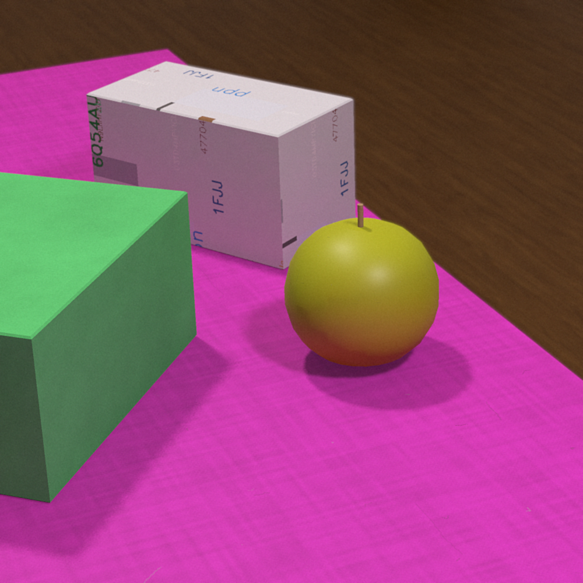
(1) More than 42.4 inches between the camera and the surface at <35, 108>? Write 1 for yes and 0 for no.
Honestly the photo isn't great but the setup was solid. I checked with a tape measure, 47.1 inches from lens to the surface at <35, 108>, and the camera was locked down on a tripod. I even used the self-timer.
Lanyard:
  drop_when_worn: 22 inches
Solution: 1
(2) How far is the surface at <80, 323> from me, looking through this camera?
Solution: The depth is 28.3 inches.
